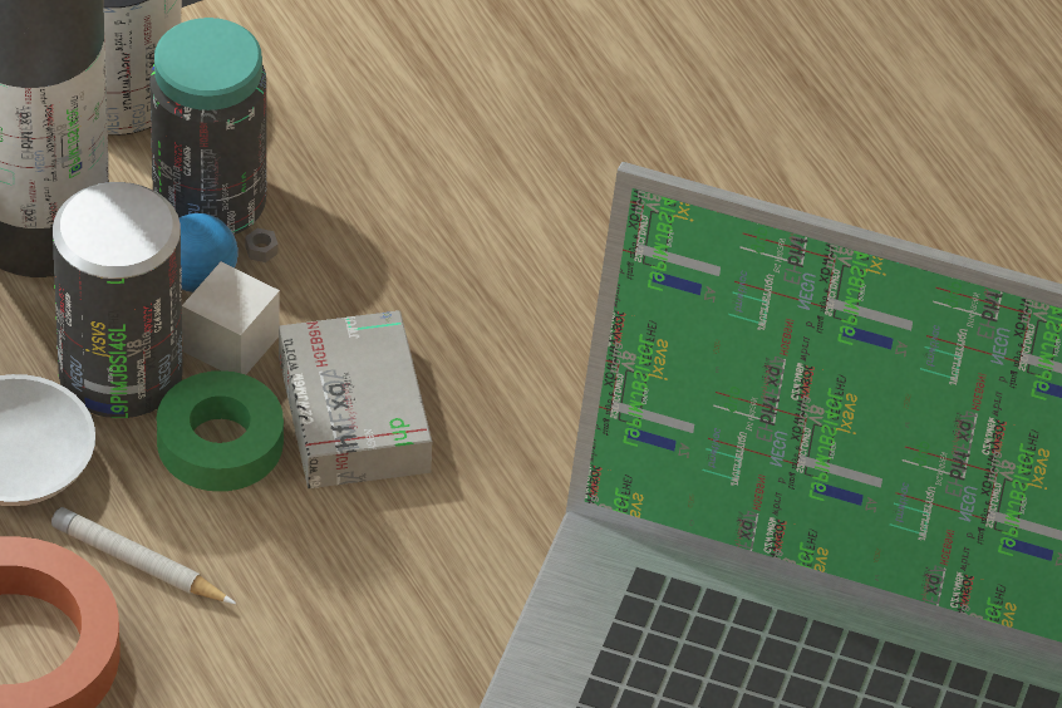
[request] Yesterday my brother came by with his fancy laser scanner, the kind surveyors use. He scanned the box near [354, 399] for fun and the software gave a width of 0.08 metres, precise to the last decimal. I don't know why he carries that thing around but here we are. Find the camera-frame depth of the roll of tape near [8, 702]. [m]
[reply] 3.22 metres
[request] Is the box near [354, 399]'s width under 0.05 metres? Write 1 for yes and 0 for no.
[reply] 0
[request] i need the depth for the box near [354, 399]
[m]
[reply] 3.37 metres
